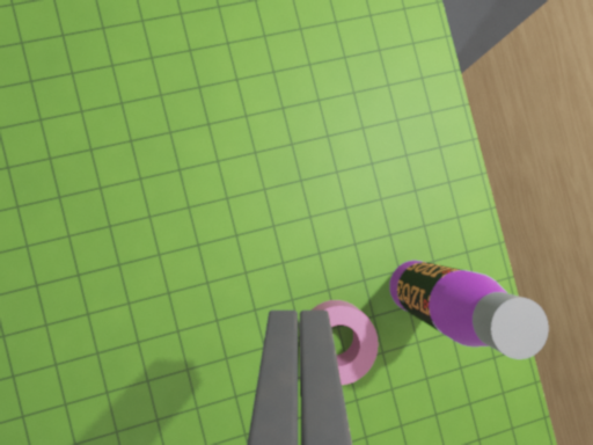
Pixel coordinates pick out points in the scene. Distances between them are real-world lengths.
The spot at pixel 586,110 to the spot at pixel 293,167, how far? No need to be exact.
Just about 54 cm.
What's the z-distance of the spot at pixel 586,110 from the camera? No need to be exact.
About 45 cm from the camera.
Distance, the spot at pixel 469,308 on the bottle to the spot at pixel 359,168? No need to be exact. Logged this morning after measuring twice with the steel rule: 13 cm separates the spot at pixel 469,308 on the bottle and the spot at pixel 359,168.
From what you told me, 13 cm.
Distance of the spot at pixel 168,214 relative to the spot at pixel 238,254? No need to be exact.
I get 6 cm.
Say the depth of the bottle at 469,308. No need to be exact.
Depth: 15 cm.
